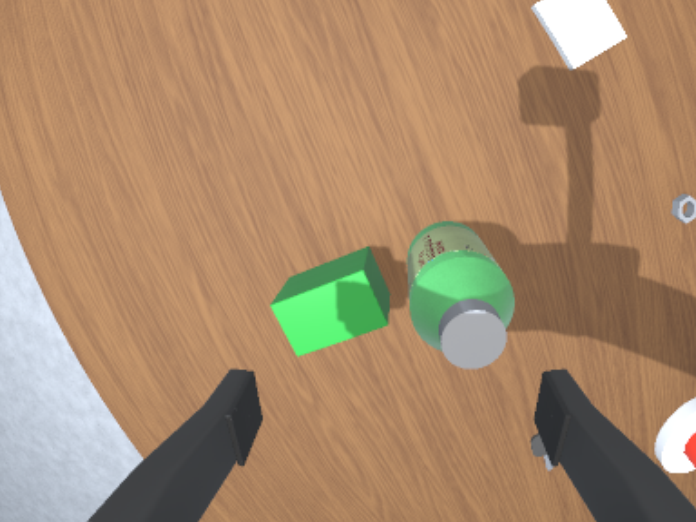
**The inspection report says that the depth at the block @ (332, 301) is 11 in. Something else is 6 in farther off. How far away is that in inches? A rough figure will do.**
17 in

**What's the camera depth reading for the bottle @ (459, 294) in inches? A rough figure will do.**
8 in

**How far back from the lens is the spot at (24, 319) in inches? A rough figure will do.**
58 in

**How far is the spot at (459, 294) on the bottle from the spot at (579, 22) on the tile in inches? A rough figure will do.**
8 in

